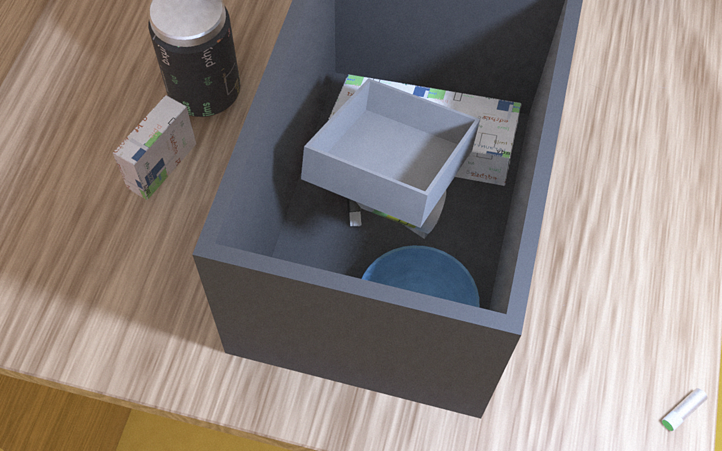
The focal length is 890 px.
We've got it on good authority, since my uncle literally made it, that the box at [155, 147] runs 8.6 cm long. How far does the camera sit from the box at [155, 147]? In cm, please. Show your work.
Physical size = 8.6 cm, as given
Endpoints: (124, 182), (187, 110)
Size in pixels = √((187 − 124)² + (182 − 110)²) = 96 px
Depth = focal length × physical size ÷ size in pixels = 890 × 8.6 ÷ 96 = 79.7 cm
